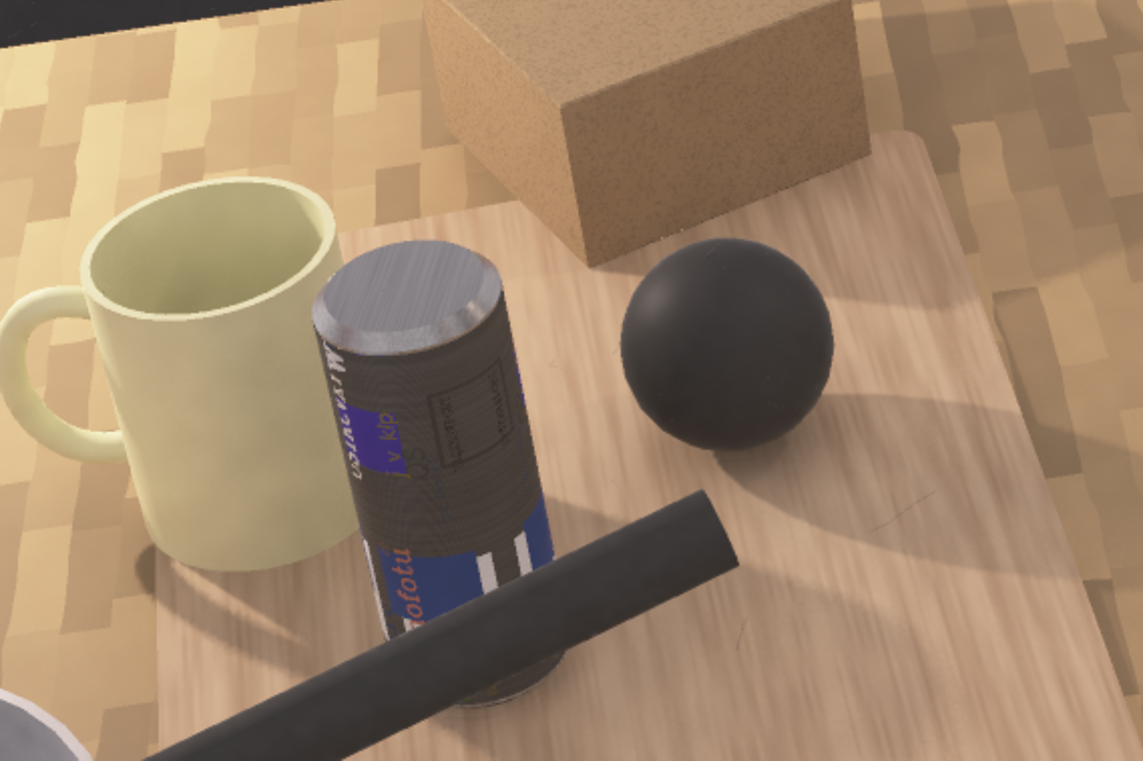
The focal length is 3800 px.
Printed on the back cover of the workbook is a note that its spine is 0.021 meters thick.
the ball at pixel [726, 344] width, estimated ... 0.065 meters.
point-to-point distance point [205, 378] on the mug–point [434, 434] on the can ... 0.116 meters.
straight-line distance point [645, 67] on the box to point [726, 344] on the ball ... 0.151 meters.
